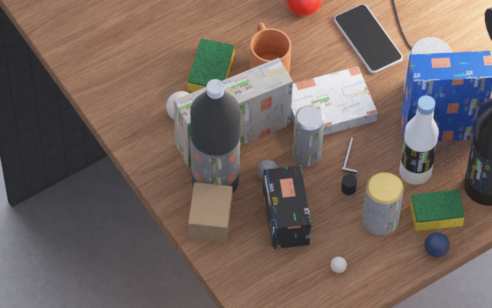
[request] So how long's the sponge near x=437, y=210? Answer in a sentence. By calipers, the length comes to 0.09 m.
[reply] It's 0.09 m long.
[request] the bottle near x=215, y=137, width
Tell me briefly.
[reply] 0.08 m wide.
